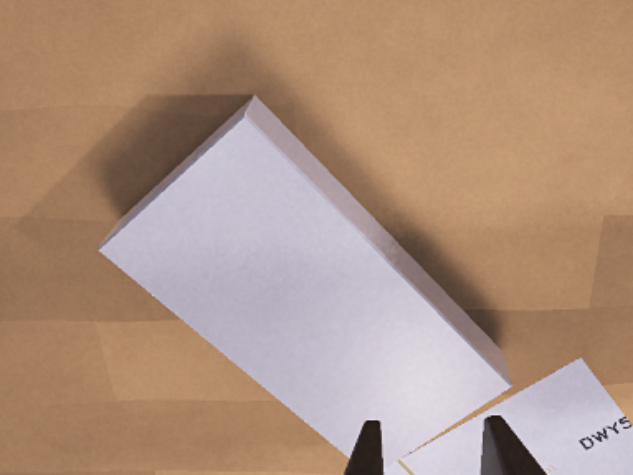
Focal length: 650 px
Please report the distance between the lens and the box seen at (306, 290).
approximately 8.5 inches
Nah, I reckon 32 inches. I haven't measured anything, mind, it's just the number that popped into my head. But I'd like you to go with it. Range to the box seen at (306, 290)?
approximately 8.5 inches
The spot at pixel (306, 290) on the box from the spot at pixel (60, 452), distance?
approximately 5.7 inches
